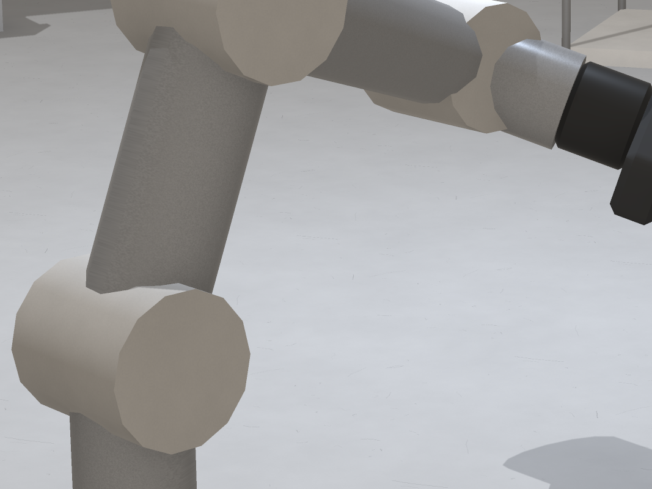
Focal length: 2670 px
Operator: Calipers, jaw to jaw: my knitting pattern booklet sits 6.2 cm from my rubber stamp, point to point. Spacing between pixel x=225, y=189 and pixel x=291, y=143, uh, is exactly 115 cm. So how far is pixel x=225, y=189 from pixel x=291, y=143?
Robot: 115 cm
